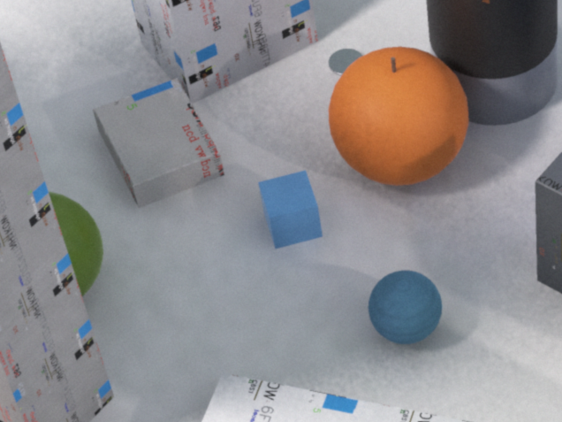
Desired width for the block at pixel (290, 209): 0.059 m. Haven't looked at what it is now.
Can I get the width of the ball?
0.039 m.
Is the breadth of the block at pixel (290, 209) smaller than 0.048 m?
Yes.
